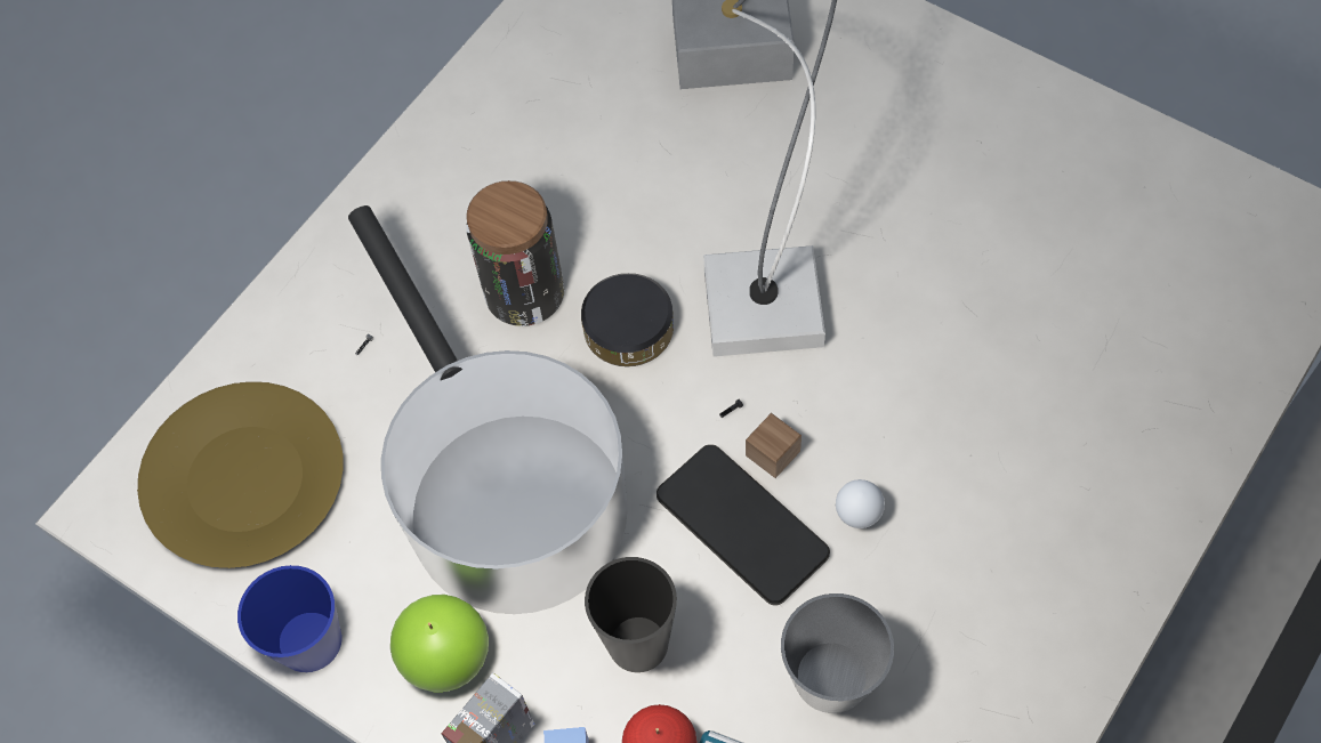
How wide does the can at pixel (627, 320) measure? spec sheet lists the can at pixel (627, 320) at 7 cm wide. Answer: 7 cm
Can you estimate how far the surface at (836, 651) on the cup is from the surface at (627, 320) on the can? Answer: 30 cm
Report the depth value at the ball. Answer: 112 cm
